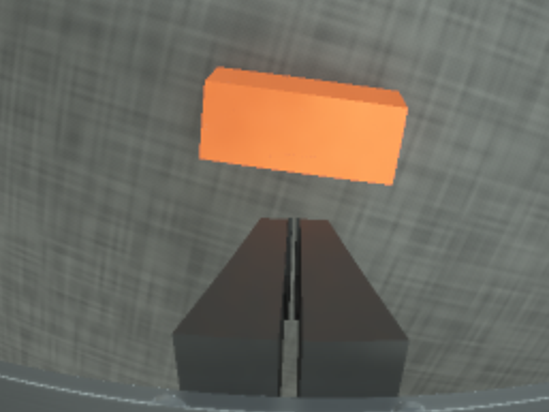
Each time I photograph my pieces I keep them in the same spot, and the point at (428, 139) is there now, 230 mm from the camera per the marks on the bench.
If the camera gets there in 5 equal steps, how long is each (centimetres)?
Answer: 4.6 centimetres
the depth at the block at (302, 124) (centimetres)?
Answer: 20.5 centimetres
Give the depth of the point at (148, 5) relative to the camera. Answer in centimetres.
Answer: 21.3 centimetres
